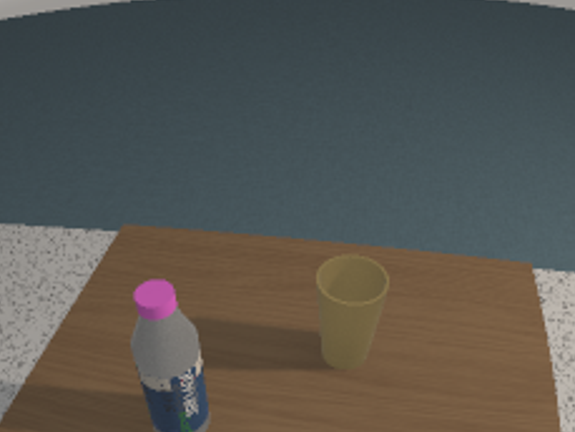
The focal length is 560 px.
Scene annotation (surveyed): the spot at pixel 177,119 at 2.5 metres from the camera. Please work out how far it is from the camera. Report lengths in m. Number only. 2.5
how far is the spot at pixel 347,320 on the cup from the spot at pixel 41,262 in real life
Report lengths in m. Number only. 0.43
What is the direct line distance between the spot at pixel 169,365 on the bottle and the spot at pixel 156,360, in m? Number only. 0.01
